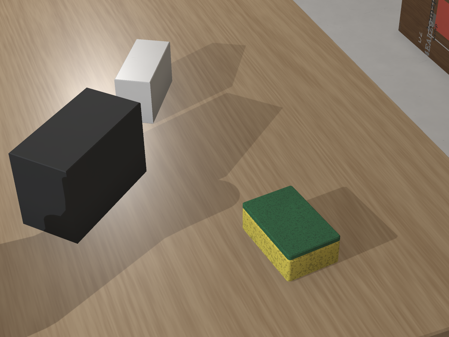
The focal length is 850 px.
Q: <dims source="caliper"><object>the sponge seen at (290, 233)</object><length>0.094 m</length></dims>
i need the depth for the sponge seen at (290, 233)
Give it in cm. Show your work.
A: Real size = 9.4 cm (your figure)
Opposite edges: (261, 196), (321, 268)
Apparent size = √((321 − 261)² + (268 − 196)²) = 94 px
Distance = focal length × real size / apparent size = 850 × 9.4 / 94 = 85.0 cm
